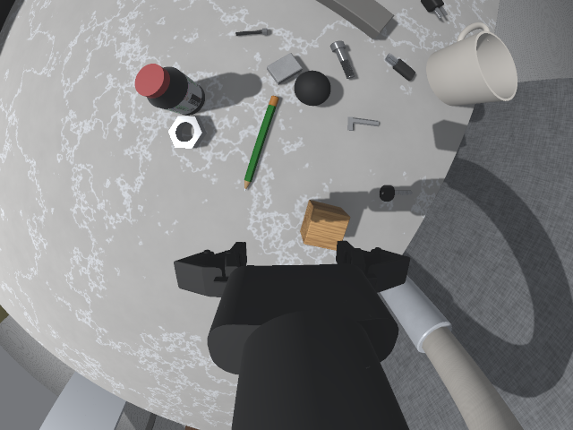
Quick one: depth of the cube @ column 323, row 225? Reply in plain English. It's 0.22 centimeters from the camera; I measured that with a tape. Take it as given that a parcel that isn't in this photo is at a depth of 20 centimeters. I think there's been a mix-up: it looks like 27.1 centimeters, not 0.22 centimeters.
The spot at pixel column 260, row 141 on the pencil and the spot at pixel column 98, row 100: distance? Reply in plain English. Estimated: 26.1 centimeters.
